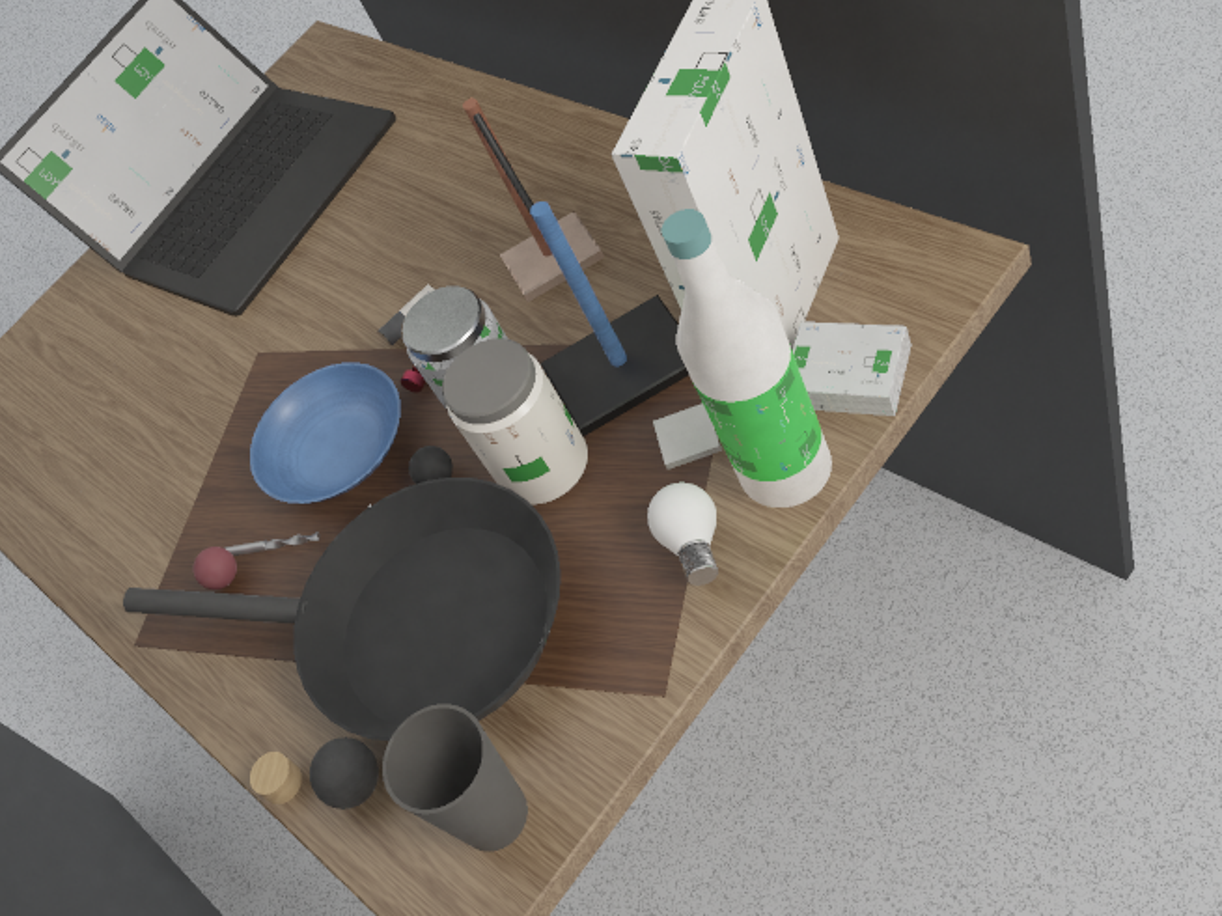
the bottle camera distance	98.9 cm
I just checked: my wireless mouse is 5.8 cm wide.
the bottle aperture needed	7.2 cm
